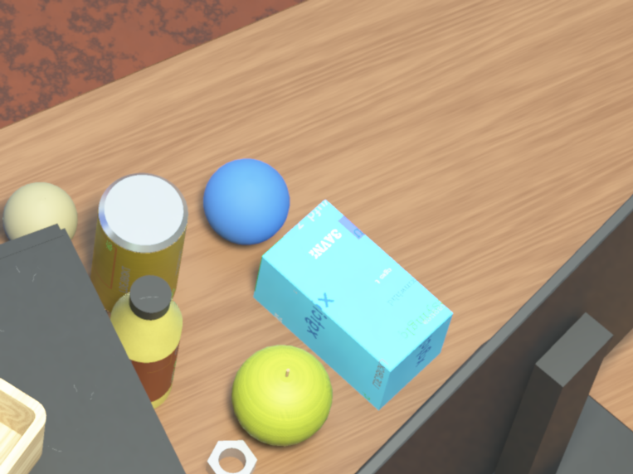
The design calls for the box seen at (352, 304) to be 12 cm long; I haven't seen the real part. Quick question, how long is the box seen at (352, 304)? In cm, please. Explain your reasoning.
Depth ≈ 282.5 cm
Opposite edges: (280, 239), (423, 368)
Size in the image = √((423 − 280)² + (368 − 239)²) = 193 px
Focal length ≈ 3750 px
Real size = depth × size in the image ÷ focal length = 282.5 × 193 ÷ 3750 = 14.5 cm
